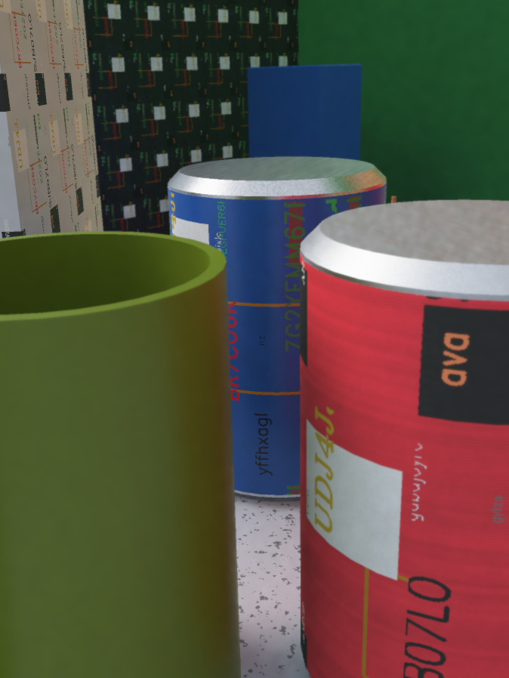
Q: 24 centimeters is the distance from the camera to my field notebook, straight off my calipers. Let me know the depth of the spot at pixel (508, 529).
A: 13.7 centimeters
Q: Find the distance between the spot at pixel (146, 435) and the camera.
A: 12.7 centimeters
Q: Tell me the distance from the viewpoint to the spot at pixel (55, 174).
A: 31.9 centimeters
